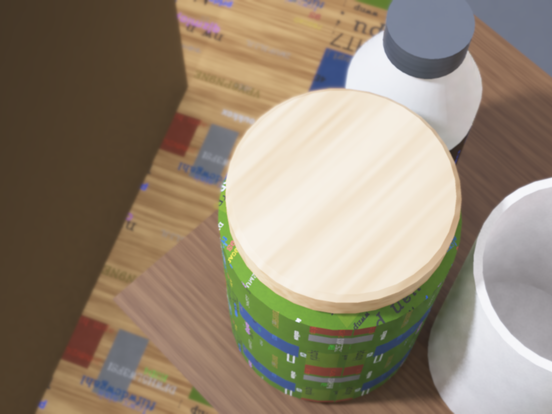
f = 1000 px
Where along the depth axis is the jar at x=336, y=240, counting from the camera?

About 31.1 cm from the camera.

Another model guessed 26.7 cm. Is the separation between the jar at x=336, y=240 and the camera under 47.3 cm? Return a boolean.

true

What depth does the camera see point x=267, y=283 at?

31.6 cm, roughly.

